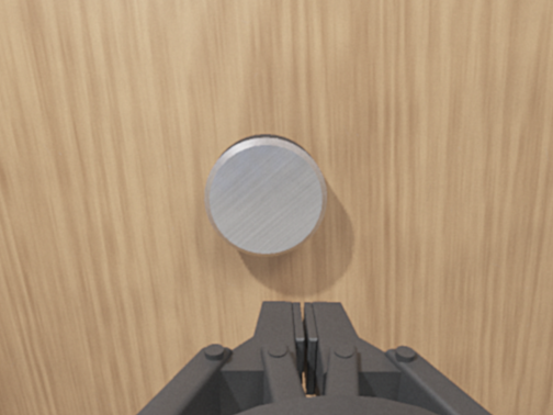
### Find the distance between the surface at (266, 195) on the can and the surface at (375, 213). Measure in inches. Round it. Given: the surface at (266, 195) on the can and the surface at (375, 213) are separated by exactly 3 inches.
3 inches

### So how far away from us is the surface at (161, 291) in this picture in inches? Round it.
10 inches

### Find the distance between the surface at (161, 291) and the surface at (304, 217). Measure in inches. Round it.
4 inches

